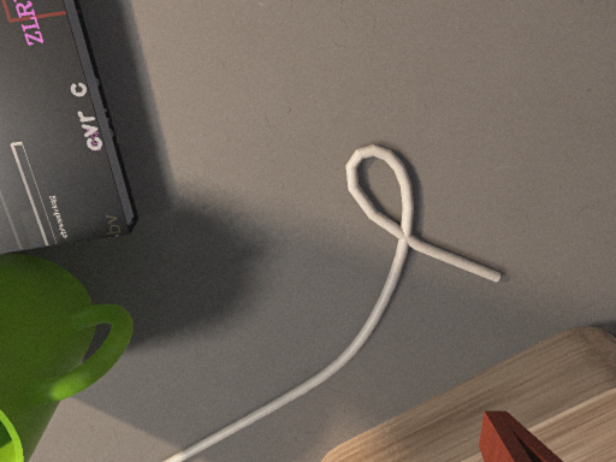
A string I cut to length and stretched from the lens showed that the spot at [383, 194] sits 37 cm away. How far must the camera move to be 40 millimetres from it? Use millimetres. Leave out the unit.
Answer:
330
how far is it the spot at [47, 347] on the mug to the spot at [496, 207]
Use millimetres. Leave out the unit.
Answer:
290
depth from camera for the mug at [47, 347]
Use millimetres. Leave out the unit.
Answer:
321
